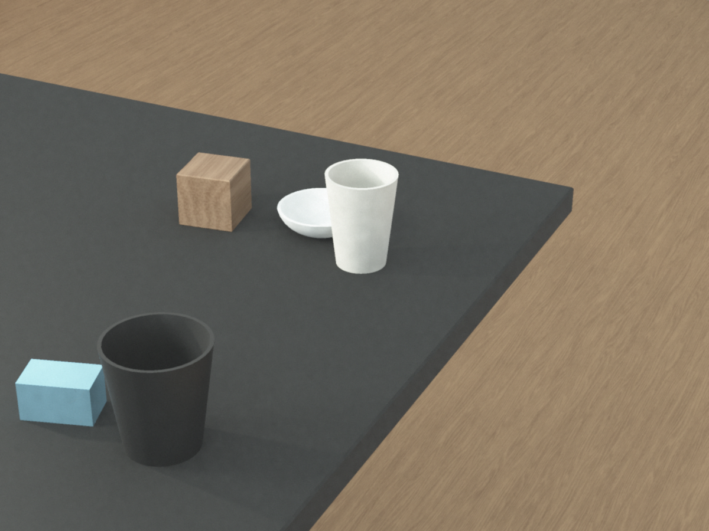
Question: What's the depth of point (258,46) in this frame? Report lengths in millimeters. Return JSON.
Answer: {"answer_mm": 4090}

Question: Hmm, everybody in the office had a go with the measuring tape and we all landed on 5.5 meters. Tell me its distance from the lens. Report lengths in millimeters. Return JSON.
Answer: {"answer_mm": 5500}

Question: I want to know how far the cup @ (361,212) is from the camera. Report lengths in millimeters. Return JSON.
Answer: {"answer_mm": 1737}

